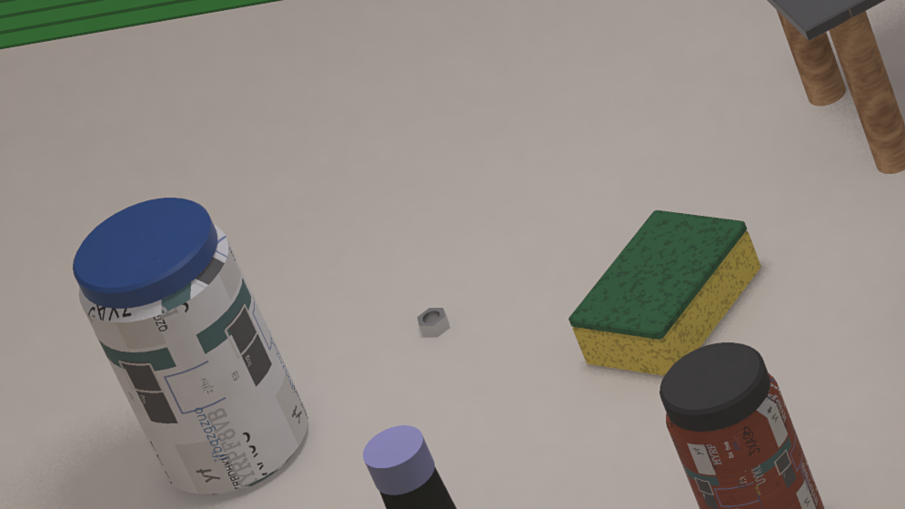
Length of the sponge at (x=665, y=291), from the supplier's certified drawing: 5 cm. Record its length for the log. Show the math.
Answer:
Actual span ≈ 5.0 cm (given)
No estimate is needed, so the answer is 5.0 cm.
